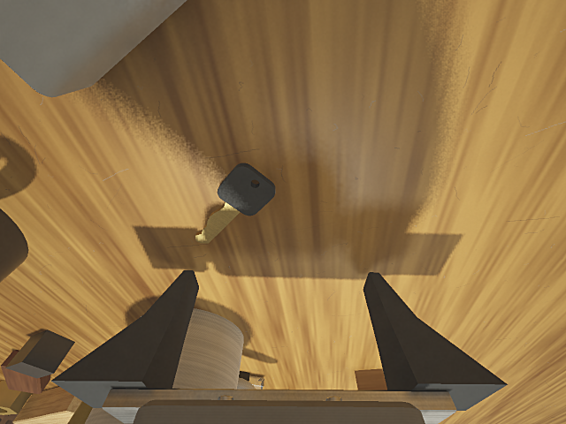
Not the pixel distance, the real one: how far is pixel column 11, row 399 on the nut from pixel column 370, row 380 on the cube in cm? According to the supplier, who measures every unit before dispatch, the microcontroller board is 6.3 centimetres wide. 37.3
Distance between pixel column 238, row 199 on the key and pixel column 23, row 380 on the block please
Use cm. 28.9
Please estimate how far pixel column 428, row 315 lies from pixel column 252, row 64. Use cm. 18.4
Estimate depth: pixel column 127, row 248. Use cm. 13.1
